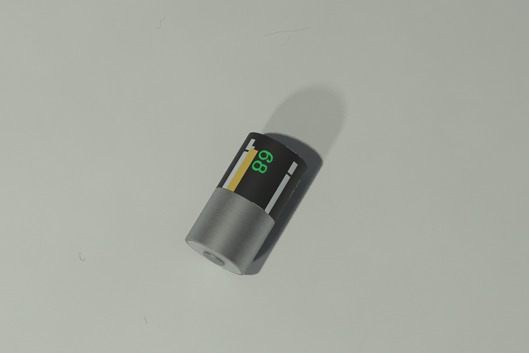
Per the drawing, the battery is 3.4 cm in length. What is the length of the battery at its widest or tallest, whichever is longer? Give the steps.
True size ≈ 3.4 cm (from the question)
There's nothing to calculate: the length is 3.4 cm.
